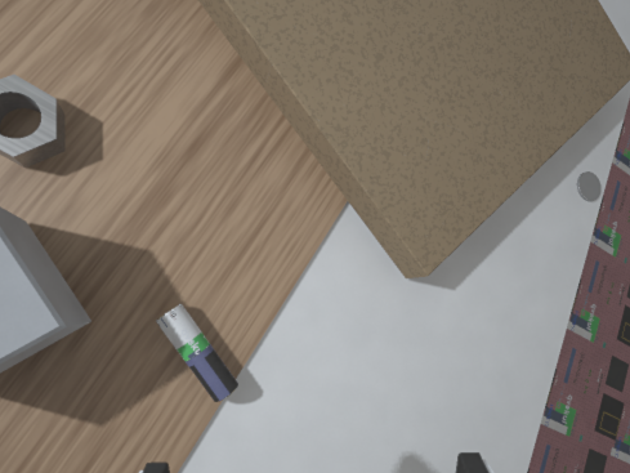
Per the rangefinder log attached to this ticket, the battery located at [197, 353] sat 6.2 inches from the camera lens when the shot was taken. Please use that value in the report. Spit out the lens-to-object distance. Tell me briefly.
From what you told me, 6.2 inches.
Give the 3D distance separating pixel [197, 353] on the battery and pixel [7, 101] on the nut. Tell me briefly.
Straight line: 4.4 inches.
